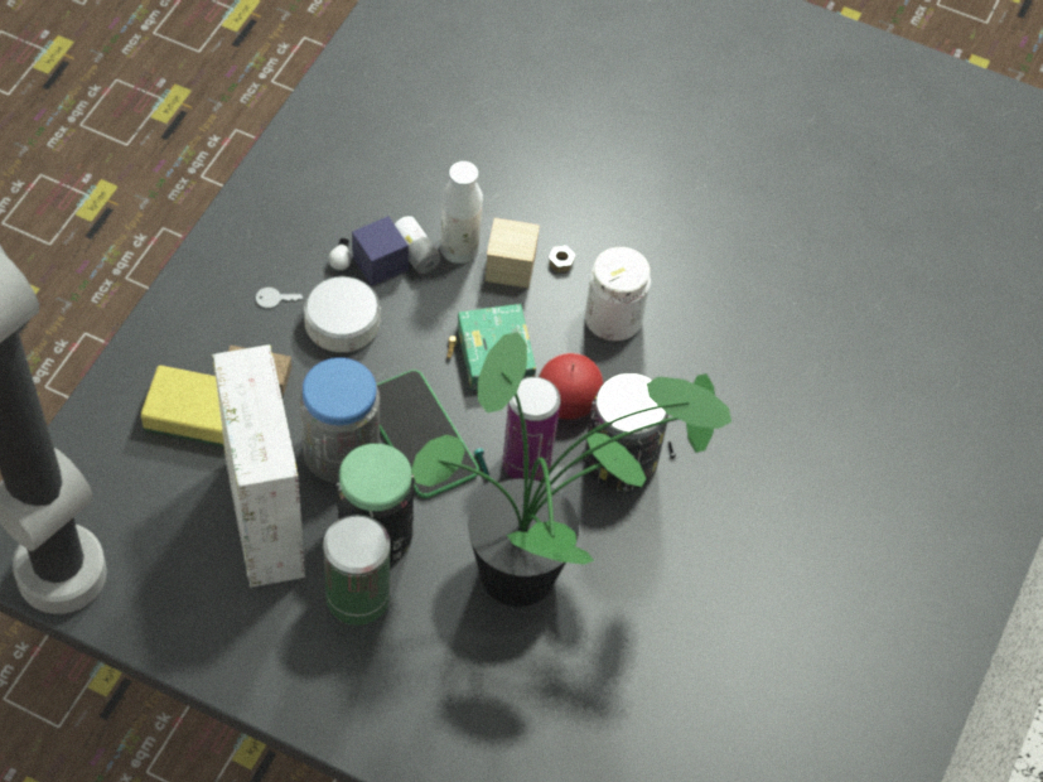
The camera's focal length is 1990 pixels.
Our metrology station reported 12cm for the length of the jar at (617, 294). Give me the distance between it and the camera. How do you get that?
True size ~ 12.0 cm (given)
Edges: (611, 340), (624, 249)
Size in the image = sqrt((624 - 611)**2 + (340 - 249)**2) = 92 px
Depth = focal length * true size / size in the image = 1990 * 12.0 / 92 = 259.6 cm
